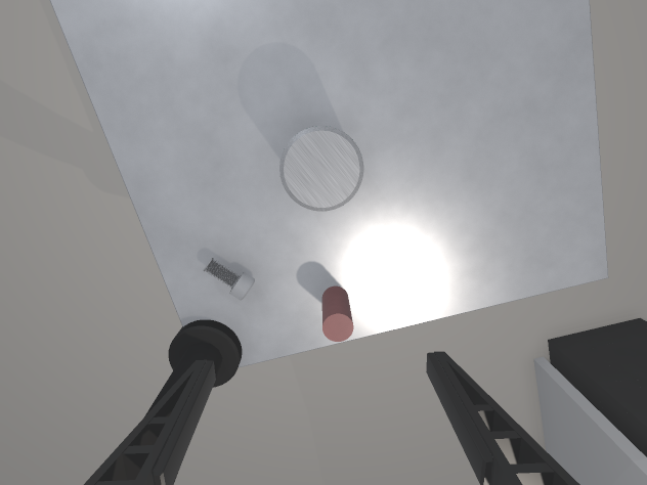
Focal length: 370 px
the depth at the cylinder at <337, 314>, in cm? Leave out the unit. 39.6
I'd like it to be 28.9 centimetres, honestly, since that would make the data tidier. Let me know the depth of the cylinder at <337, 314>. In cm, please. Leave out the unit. 39.6
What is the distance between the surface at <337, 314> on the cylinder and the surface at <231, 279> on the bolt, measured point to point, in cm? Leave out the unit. 13.6
